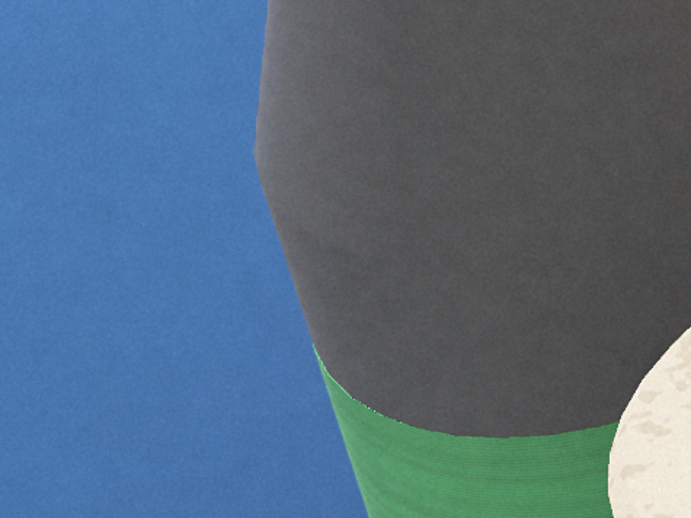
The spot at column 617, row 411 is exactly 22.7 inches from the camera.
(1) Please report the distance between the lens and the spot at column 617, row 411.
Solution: 22.7 inches
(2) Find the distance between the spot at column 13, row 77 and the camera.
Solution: approx. 34.7 inches
